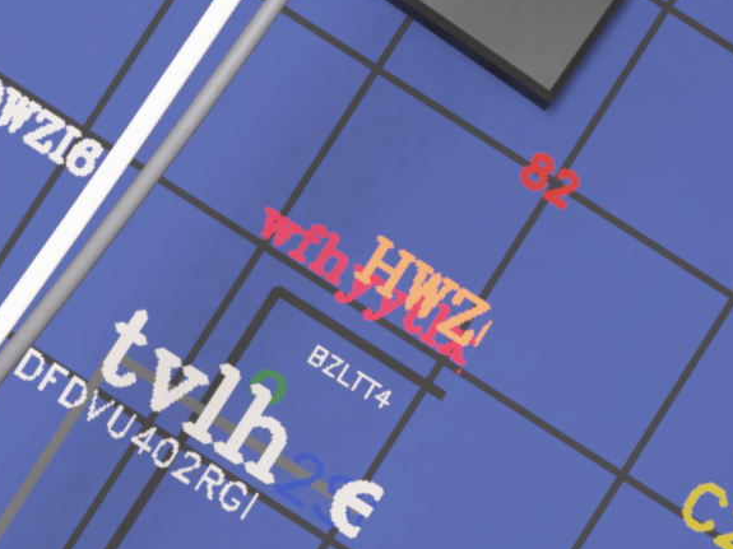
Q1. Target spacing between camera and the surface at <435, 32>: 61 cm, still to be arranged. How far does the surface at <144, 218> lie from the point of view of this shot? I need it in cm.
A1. 80 cm

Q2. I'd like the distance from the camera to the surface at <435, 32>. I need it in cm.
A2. 81 cm

